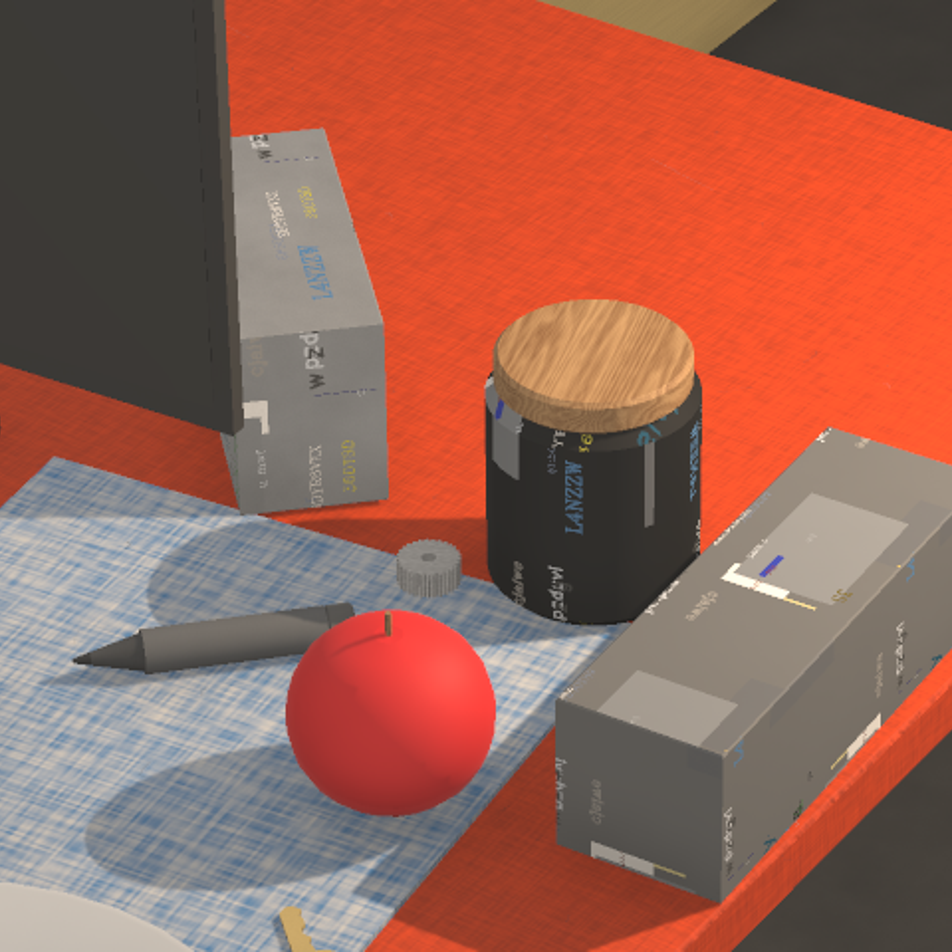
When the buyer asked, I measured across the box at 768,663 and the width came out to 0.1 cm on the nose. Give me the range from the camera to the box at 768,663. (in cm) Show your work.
0.1 cm can't be right, so I'll go by the picture.
Actual size ≈ 10.2 cm
Edges: (678, 576), (864, 744)
Size in pixels = √((864 - 678)² + (744 - 576)²) = 251 px
Focal length ≈ 5290 px
Distance from the camera = focal length × actual size / size in pixels = 5290 × 10.2 / 251 = 215.0 cm
